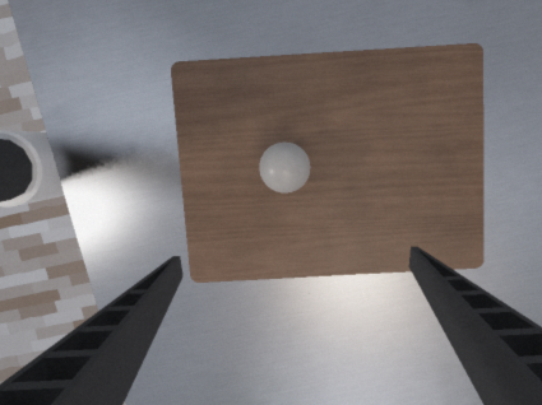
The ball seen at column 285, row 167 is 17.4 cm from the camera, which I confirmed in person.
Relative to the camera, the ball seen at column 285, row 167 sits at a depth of 17.4 cm.
